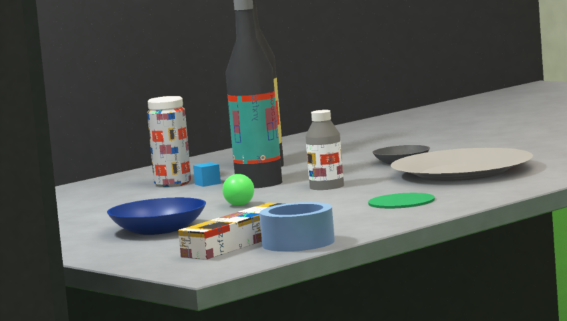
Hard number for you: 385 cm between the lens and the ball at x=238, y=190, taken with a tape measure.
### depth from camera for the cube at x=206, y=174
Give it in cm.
Approx. 412 cm

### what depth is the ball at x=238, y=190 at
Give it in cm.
385 cm

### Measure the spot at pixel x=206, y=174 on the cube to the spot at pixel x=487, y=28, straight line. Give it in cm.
Approx. 123 cm

